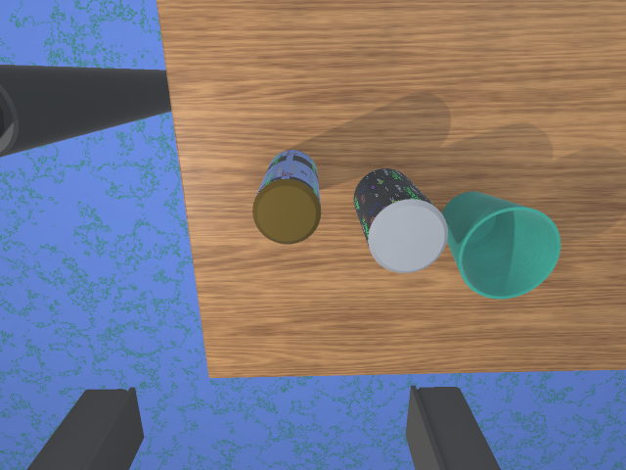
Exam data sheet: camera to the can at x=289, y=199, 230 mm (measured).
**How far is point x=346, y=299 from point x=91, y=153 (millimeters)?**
It comes to 731 mm.

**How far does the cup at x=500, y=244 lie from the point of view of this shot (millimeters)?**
Depth: 330 mm.

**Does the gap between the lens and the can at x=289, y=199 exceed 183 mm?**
yes

